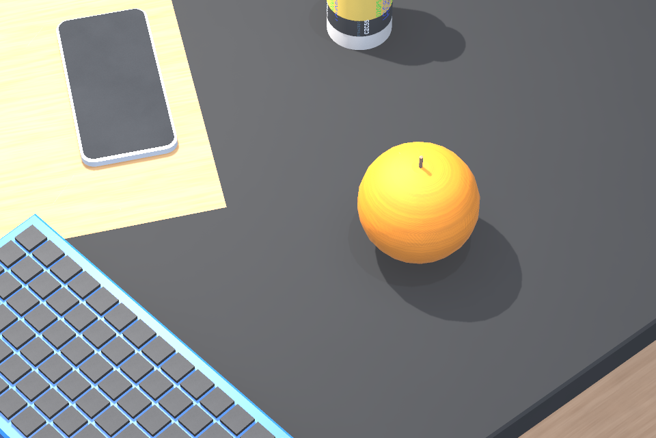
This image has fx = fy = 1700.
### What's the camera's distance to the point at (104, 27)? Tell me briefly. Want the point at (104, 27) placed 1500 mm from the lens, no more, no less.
Around 1319 mm.

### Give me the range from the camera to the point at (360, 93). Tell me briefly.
Approximately 1287 mm.

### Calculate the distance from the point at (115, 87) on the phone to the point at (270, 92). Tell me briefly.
roughly 116 mm

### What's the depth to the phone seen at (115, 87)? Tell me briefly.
The camera is 1281 mm from the phone seen at (115, 87).

